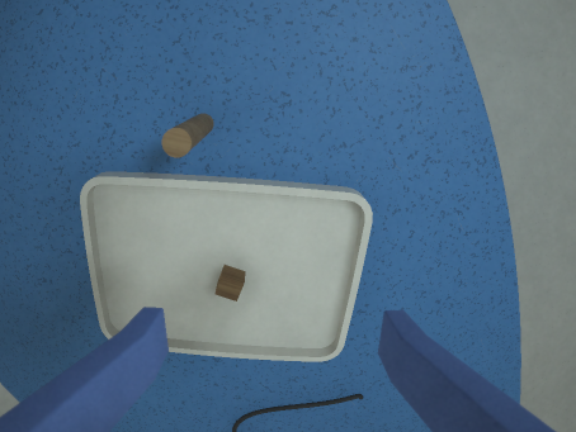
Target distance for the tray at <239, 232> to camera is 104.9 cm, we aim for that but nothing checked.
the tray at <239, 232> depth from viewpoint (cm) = 30.4
